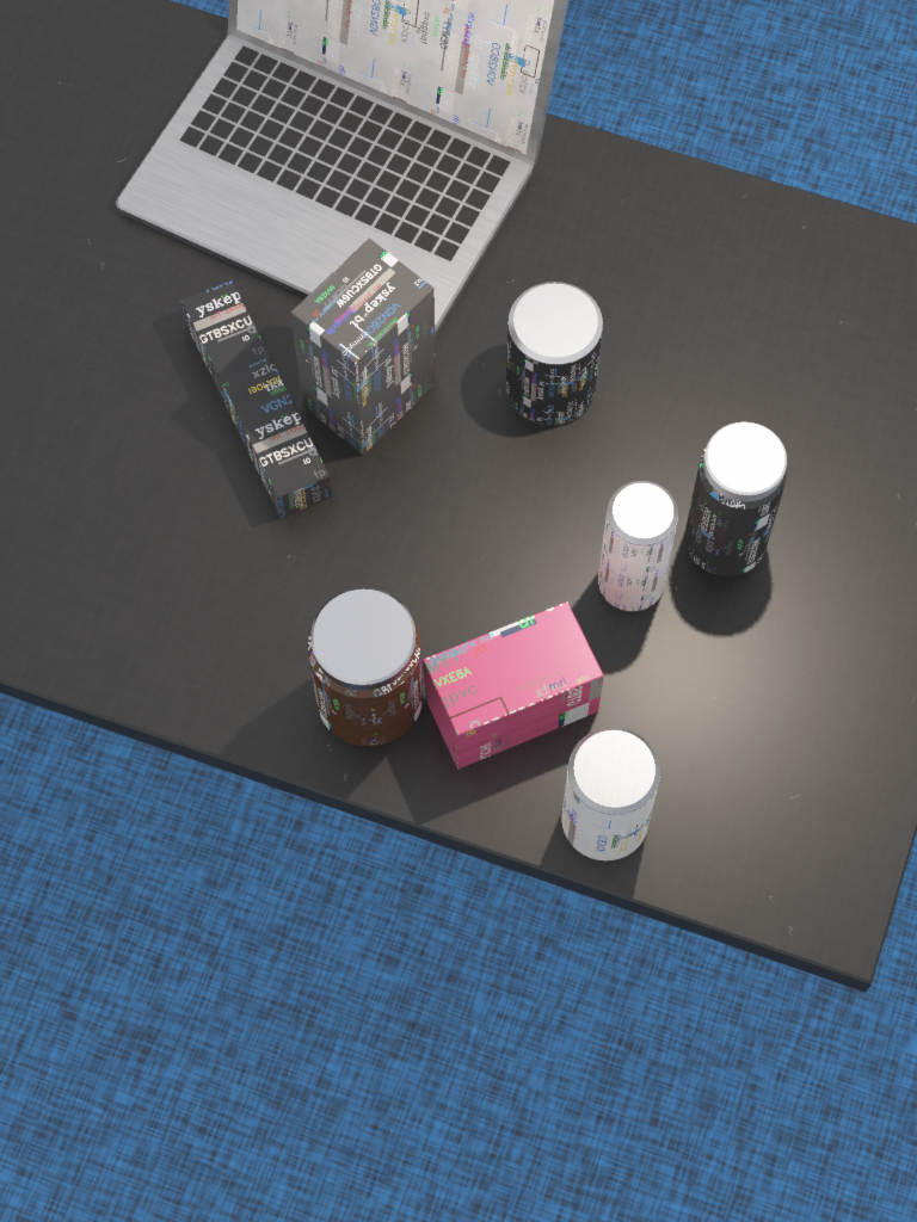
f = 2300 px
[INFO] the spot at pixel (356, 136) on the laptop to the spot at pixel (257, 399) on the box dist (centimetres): 28
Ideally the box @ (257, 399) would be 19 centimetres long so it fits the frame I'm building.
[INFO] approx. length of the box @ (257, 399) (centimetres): 20
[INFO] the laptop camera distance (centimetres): 198
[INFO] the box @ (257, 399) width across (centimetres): 5
